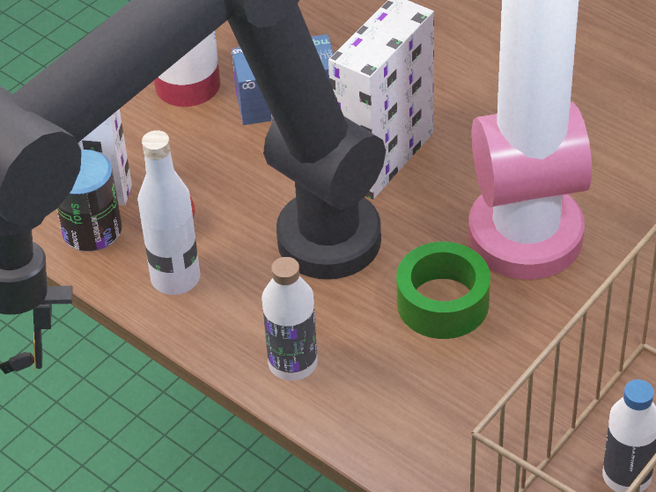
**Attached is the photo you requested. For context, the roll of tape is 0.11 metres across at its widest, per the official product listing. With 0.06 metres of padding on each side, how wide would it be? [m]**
It works out to 0.23 metres.

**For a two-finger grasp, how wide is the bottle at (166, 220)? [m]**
0.06 metres wide.

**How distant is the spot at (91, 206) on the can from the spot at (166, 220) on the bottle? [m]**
0.14 metres

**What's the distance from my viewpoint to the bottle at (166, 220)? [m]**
The camera is 2.08 metres from the bottle at (166, 220).

